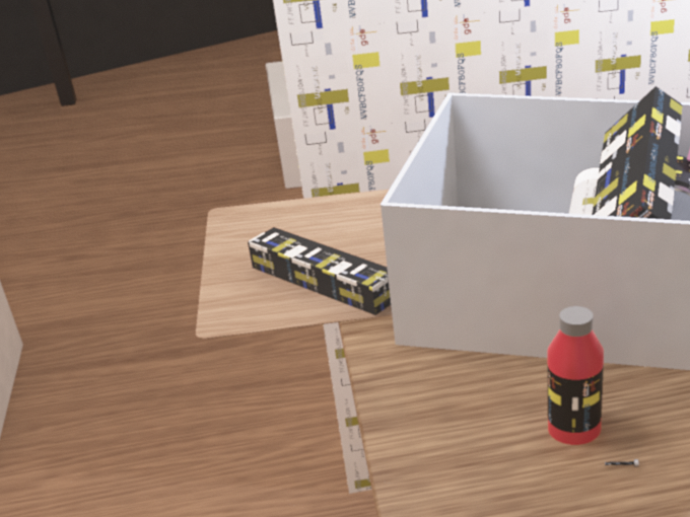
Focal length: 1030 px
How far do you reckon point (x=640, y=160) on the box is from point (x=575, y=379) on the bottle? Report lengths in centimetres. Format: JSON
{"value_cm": 25.6}
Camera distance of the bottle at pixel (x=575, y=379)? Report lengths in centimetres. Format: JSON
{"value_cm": 93.4}
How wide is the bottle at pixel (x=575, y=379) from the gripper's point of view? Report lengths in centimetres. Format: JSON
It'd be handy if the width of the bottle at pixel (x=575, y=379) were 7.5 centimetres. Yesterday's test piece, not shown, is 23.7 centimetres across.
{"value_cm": 4.9}
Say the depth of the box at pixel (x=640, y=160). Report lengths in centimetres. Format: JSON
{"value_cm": 104.2}
